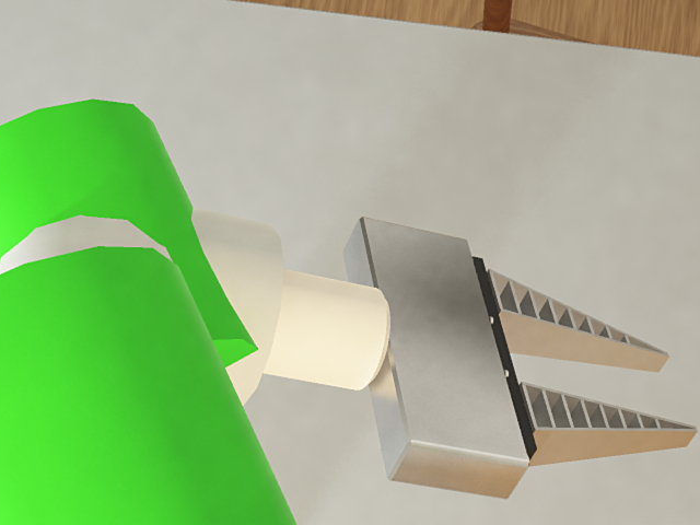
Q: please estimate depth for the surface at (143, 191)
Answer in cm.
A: 68.6 centimetres
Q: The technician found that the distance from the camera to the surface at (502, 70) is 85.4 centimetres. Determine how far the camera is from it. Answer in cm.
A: 85.4 centimetres
